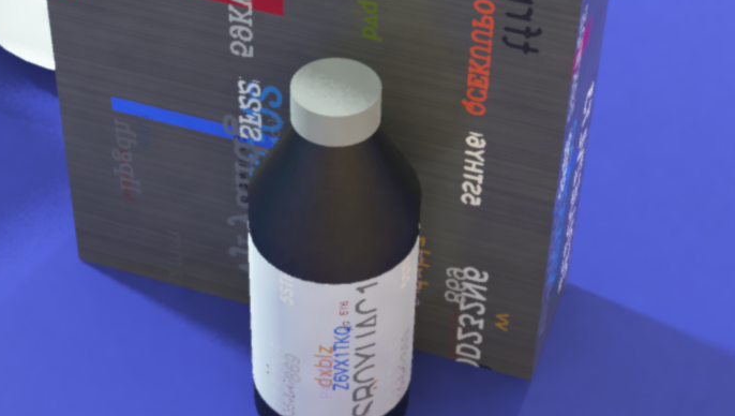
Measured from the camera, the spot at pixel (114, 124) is 0.676 meters away.
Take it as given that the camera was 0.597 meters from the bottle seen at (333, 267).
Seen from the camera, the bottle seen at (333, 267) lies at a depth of 0.597 meters.
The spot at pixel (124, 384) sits 0.689 meters from the camera.
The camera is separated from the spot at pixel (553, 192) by 0.625 meters.
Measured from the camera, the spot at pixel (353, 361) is 0.631 meters away.
